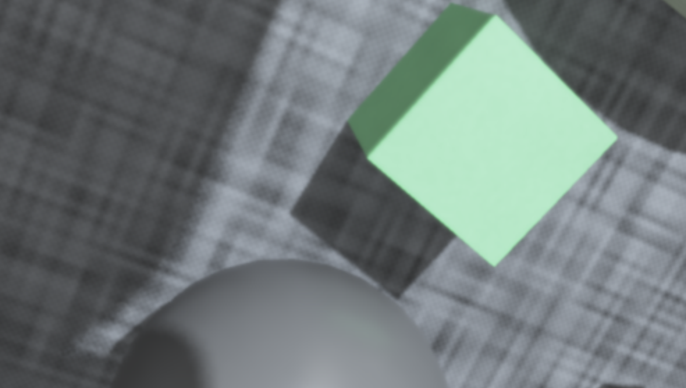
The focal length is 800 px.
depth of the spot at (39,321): 0.115 m
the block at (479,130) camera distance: 0.091 m
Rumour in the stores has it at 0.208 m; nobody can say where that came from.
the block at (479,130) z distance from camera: 0.091 m
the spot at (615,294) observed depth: 0.124 m
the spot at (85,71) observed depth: 0.106 m
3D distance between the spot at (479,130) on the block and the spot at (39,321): 0.068 m
